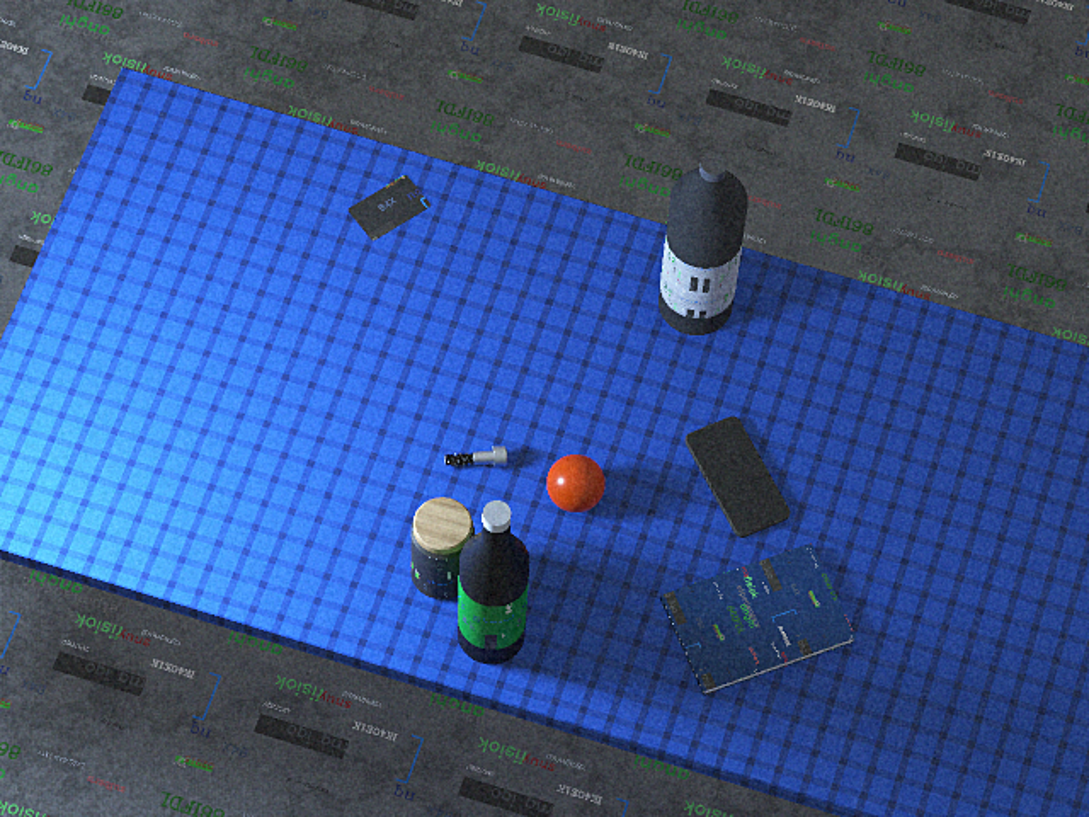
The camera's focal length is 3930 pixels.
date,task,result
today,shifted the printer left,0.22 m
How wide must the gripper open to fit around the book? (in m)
0.13 m
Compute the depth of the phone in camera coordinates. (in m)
4.52 m
